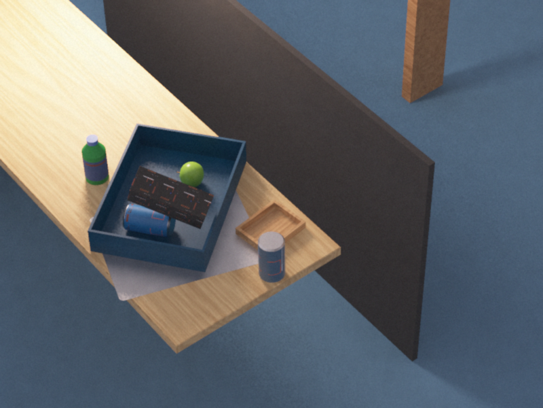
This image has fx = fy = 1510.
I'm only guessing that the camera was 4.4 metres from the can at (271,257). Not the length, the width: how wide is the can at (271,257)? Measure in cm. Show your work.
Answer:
Depth ≈ 366.3 cm
Edge pixels: (258, 257), (284, 257)
Size in the image = 284 − 258 = 26 px
Real size = depth × size in the image / focal length = 366.3 × 26 / 1510 = 6.3 cm
